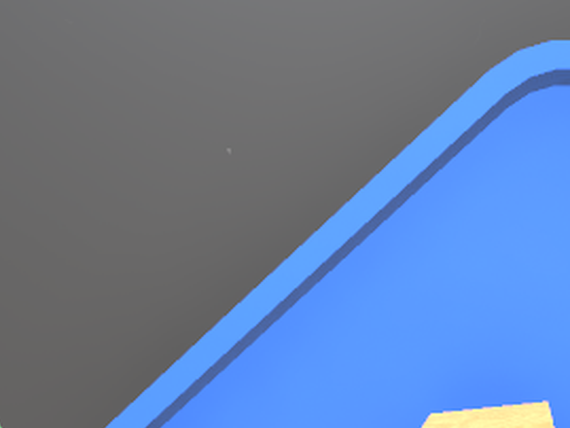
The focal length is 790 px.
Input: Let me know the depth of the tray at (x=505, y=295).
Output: 19.8 cm
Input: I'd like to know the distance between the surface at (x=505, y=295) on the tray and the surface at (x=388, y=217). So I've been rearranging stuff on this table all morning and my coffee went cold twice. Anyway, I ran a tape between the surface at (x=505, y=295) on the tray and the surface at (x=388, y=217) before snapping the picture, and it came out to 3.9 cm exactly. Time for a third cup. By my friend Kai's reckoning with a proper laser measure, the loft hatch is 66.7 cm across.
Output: 3.9 cm
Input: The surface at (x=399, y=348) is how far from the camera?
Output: 21.6 cm
